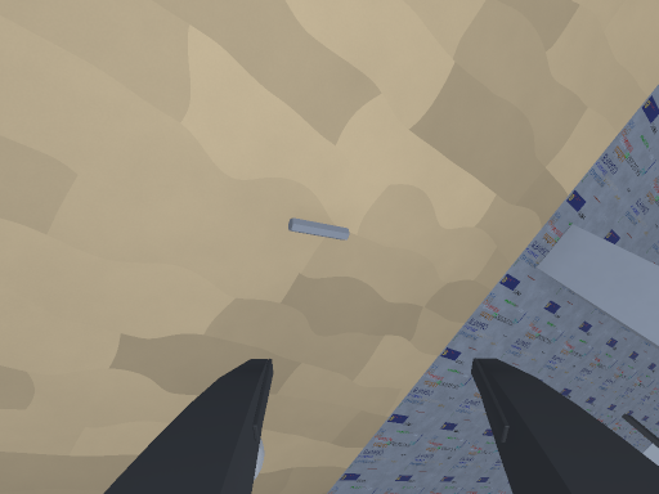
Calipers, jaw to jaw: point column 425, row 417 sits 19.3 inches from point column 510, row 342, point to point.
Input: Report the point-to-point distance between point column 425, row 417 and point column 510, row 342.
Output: 19.3 inches
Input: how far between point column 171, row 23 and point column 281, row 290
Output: approximately 5.4 inches
